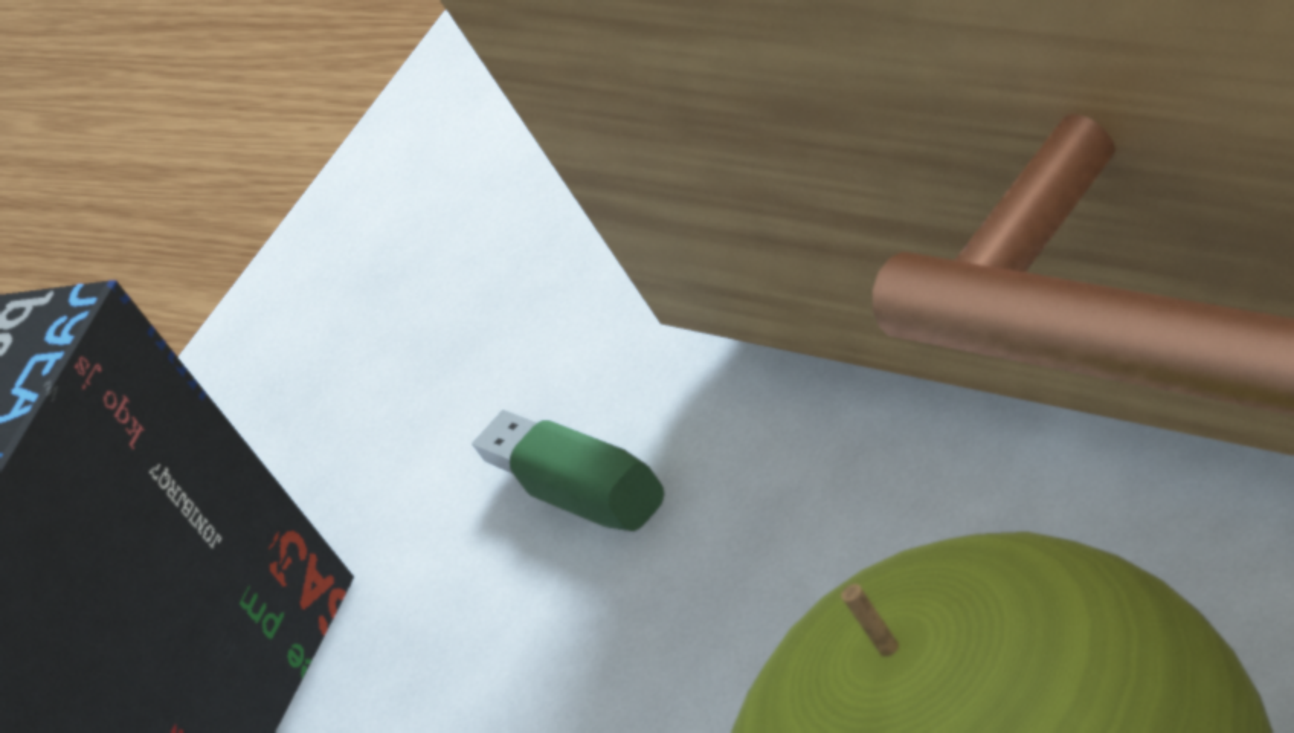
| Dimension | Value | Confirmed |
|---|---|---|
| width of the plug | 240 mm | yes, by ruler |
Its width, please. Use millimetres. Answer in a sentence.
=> I think there's been a mix-up: it looks like 12 mm, not 240 mm.
